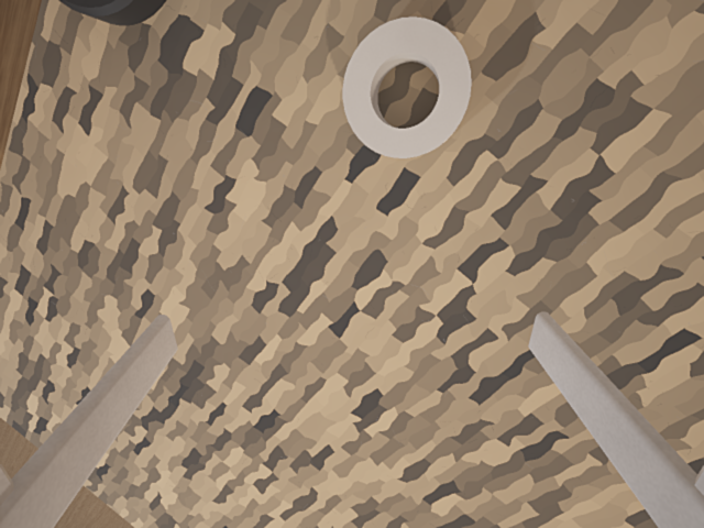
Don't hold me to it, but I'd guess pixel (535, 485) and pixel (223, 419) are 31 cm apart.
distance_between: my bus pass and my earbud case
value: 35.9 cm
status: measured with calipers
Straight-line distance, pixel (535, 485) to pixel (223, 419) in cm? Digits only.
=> 23.3
